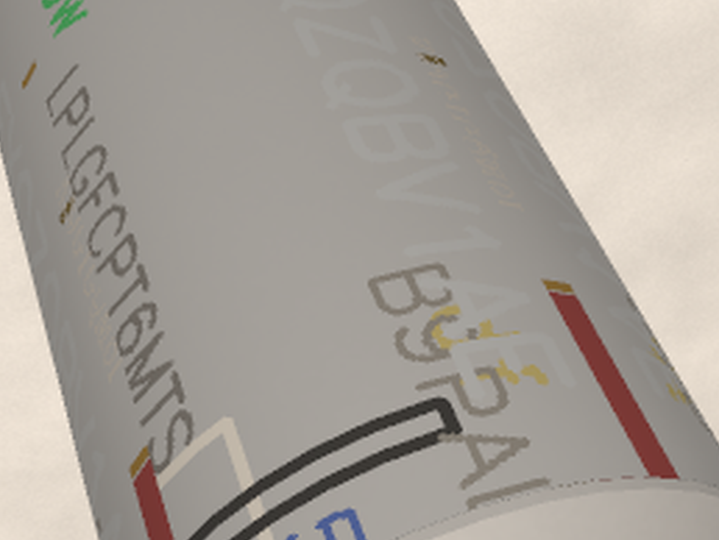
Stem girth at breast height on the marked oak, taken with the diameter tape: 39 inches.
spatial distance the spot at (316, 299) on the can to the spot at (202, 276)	0.4 inches.
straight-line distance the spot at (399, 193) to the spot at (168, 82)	1 inch.
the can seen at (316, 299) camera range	4.7 inches.
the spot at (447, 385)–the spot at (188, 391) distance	0.8 inches.
